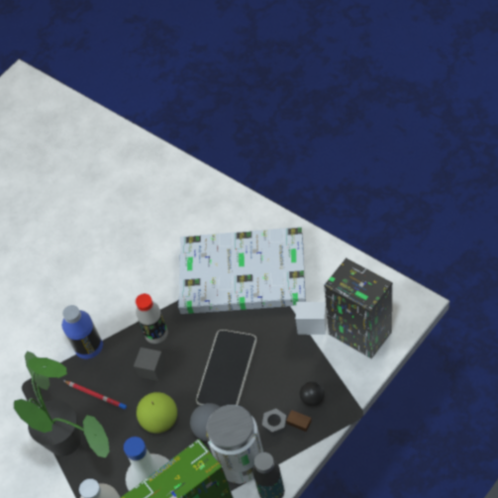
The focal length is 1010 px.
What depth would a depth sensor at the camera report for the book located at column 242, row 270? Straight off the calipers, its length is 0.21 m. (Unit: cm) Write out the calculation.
Real size ≈ 21.0 cm (from the question)
Edges: (179, 274), (303, 265)
Apparent size = √((303 - 179)² + (274 - 265)²) = 124 px
Depth = focal length × real size / apparent size = 1010 × 21.0 / 124 = 171.0 cm
